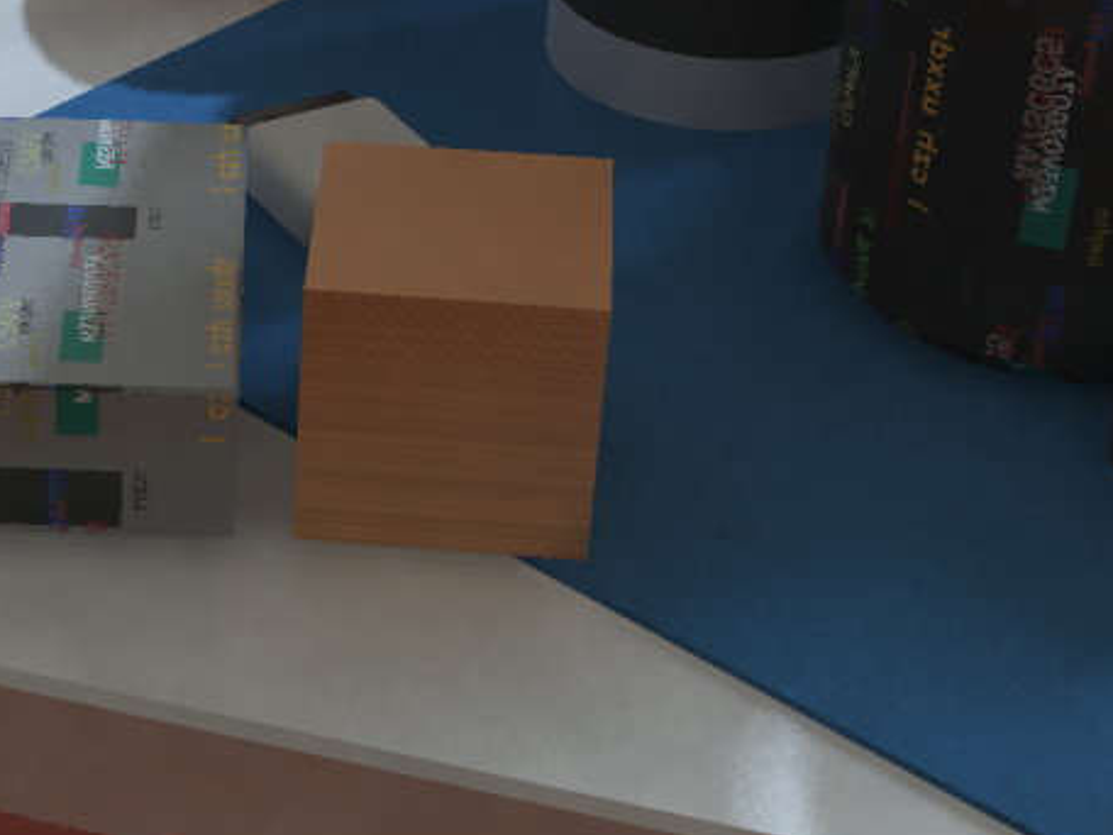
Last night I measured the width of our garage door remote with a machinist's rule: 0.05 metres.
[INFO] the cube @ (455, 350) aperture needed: 0.05 metres
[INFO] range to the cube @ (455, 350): 0.54 metres
